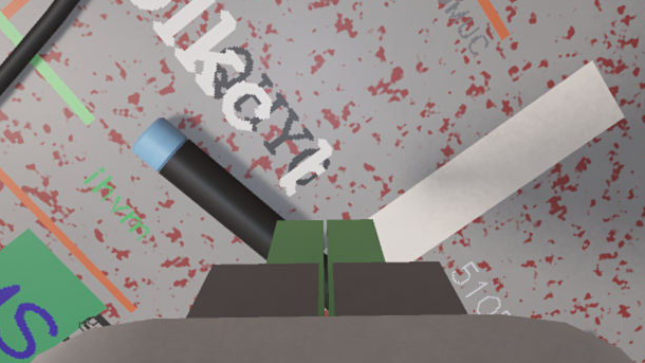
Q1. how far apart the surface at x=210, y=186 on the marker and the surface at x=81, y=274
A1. 7.6 centimeters

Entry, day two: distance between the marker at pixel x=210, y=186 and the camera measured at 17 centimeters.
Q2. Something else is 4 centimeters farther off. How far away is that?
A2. 21 centimeters

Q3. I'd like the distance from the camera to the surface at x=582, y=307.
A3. 20.6 centimeters

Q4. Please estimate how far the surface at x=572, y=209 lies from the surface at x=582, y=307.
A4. 4.5 centimeters

